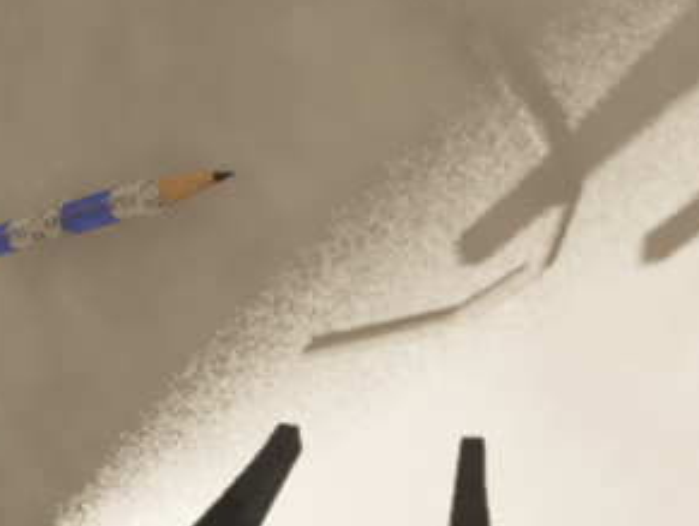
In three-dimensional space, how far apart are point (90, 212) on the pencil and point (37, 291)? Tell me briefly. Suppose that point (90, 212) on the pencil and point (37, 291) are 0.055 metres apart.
The straight-line distance between point (90, 212) on the pencil and point (37, 291) is 0.055 metres.

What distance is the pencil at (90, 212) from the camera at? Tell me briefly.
Relative to the camera, the pencil at (90, 212) sits at a depth of 0.184 metres.

